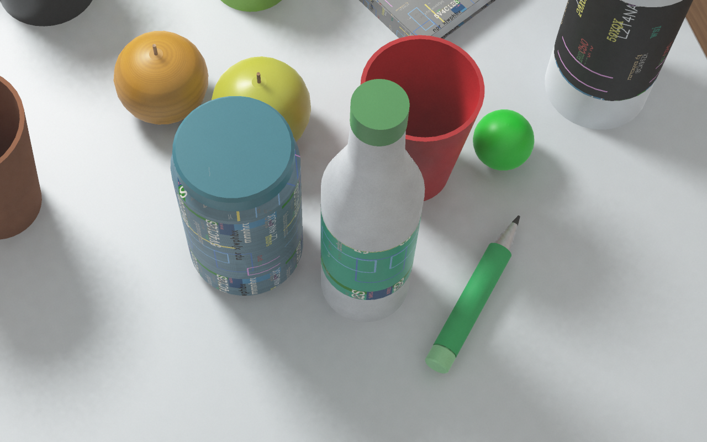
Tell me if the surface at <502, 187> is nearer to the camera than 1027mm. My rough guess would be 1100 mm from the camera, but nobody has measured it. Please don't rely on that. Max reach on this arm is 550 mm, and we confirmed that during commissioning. Yes
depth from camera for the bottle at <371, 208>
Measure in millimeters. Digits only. 666
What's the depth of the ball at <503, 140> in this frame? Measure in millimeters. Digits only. 822
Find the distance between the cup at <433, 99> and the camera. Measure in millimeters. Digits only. 823
